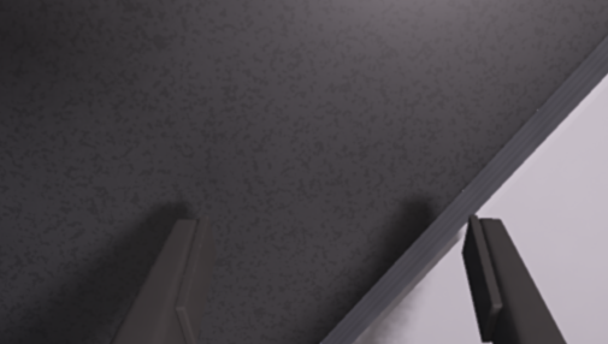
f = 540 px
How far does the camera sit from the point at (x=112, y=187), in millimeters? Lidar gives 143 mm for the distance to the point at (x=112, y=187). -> 143 mm.
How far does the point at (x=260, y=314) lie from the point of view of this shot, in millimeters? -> 162 mm.
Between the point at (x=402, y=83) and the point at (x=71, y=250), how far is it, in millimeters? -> 96 mm.
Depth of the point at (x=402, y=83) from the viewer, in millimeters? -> 136 mm.
